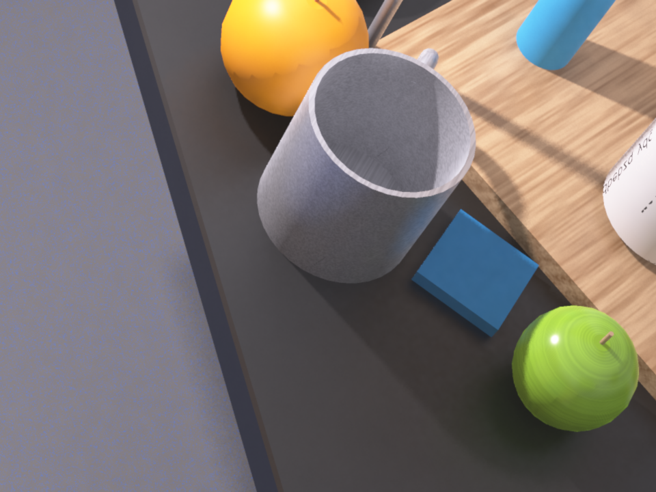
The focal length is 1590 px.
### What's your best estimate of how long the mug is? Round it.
About 13 centimetres

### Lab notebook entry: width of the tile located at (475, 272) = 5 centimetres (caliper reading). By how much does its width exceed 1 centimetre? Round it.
4 centimetres

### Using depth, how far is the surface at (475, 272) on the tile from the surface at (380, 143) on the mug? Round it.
About 8 centimetres

